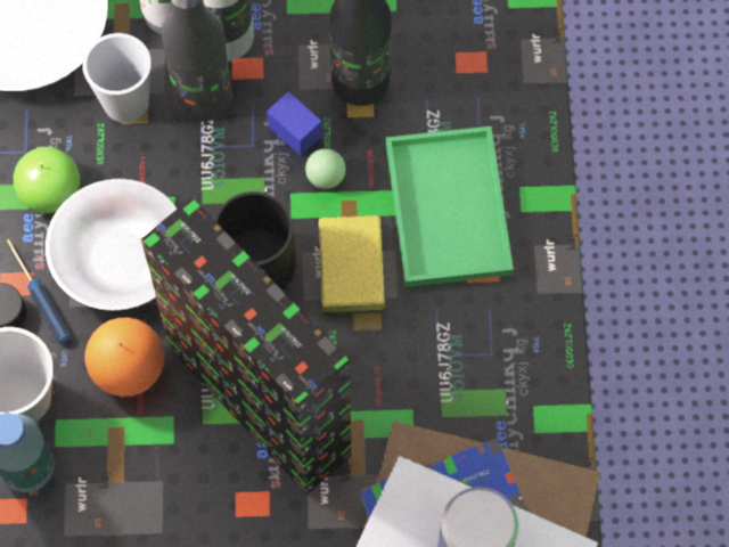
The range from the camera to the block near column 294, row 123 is 6.8 ft.
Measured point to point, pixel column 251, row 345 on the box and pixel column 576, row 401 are 1.4 ft apart.
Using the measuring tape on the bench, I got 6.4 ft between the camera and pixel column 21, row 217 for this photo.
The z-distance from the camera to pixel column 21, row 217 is 6.4 ft.
